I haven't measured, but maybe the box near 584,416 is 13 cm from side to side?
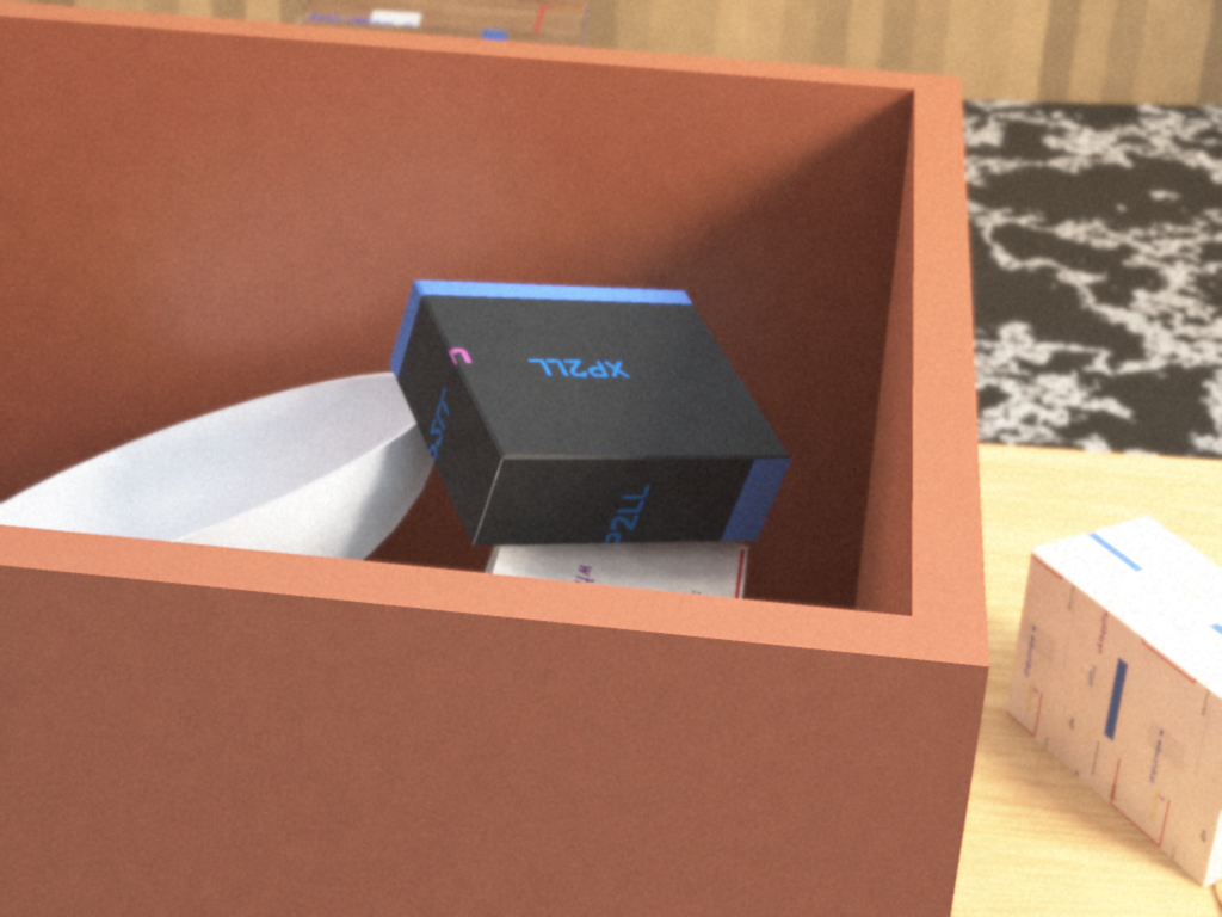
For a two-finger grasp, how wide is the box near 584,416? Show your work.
Depth ≈ 57.5 cm
Opposite edges: (412, 413), (761, 413)
Apparent span = 761 − 412 = 349 px
Focal length ≈ 2180 px
True span = depth × apparent span / focal length = 57.5 × 349 / 2180 = 9.2 cm
